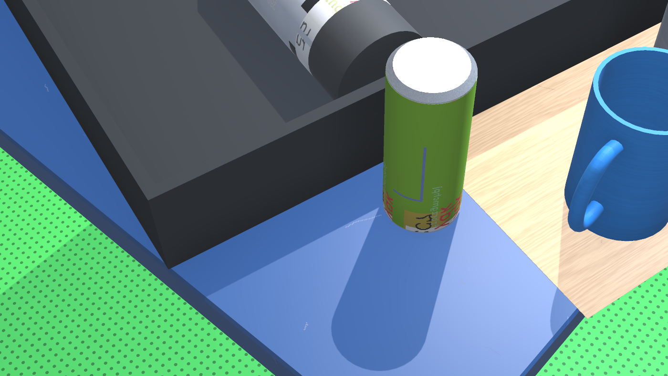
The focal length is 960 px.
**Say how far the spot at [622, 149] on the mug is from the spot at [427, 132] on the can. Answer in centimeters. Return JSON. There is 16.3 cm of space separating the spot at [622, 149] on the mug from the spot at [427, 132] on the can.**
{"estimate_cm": 16.3}

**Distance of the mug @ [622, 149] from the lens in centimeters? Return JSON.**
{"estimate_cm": 78.9}

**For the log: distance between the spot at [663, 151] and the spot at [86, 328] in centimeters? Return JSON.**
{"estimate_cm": 154.7}

